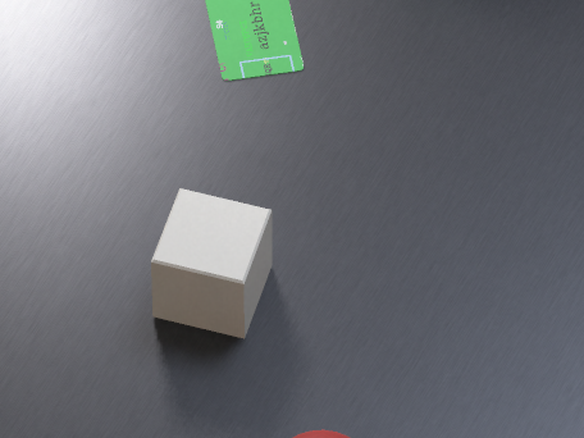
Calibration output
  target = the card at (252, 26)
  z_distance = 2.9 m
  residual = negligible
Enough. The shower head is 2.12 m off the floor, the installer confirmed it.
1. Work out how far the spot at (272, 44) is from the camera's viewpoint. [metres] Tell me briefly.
2.89 m from the camera.
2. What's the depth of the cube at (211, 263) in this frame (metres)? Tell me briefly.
2.75 m from the camera.
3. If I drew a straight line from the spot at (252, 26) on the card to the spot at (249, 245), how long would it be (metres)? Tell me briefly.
0.18 m
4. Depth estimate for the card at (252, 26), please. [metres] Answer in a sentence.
You said it's 2.9 m.
